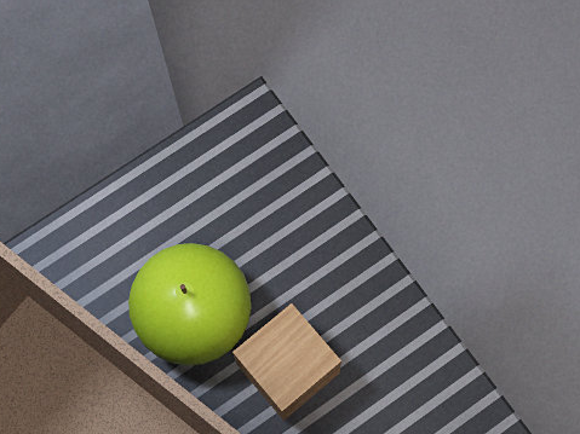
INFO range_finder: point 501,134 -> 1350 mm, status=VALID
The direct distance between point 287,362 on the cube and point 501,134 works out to 808 mm.
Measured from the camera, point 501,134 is 1350 mm away.
